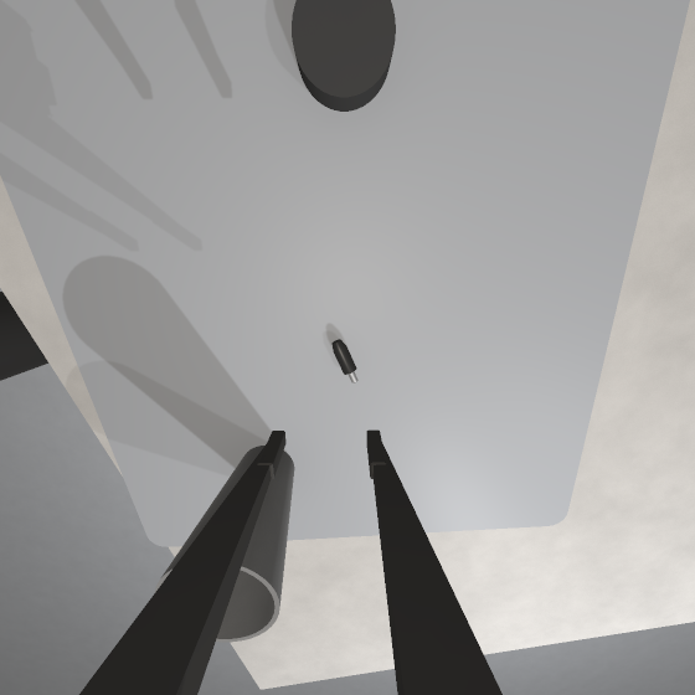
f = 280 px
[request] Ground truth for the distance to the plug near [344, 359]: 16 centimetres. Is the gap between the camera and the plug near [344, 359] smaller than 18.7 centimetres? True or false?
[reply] true
